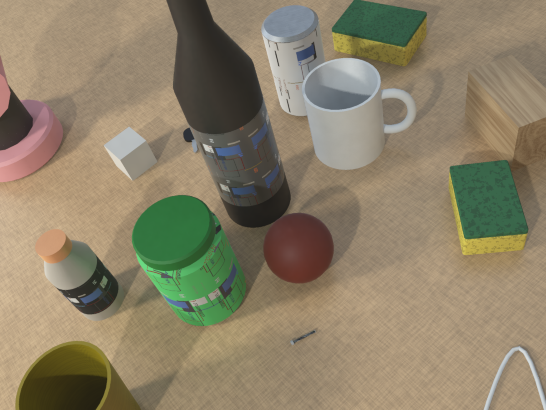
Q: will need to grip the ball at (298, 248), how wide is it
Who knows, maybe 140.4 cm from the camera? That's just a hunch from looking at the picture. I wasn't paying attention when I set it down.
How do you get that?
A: Distance ≈ 56.0 cm
Opposite edges: (273, 223), (323, 273)
Size in pixels = √((323 - 273)² + (273 - 223)²) = 71 px
Focal length ≈ 580 px
Actual size = distance · size in pixels / focal length = 56.0 · 71 / 580 = 6.9 cm
